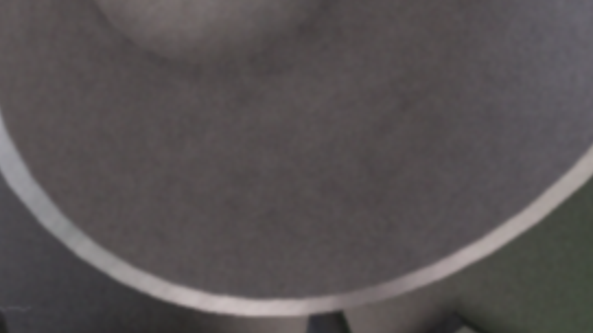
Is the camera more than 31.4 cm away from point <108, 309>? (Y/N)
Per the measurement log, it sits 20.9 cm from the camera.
N.

